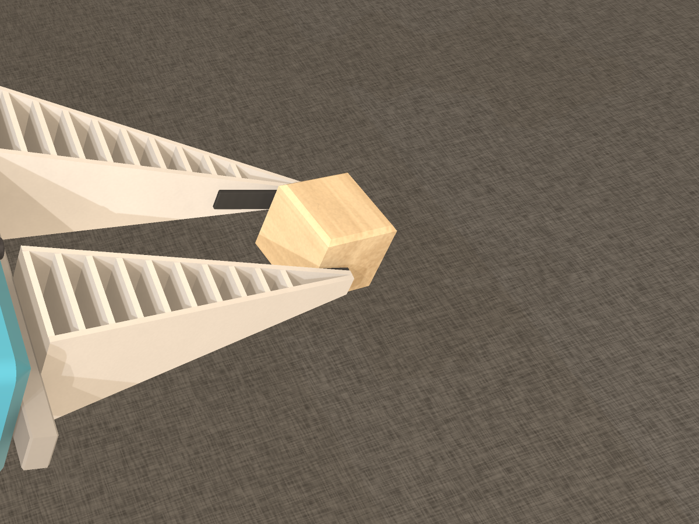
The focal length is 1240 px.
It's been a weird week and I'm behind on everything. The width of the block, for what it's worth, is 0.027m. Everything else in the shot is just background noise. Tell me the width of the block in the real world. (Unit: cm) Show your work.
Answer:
Physical size = 2.7 cm (from the question)
There's nothing to calculate: the width is 2.7 cm.
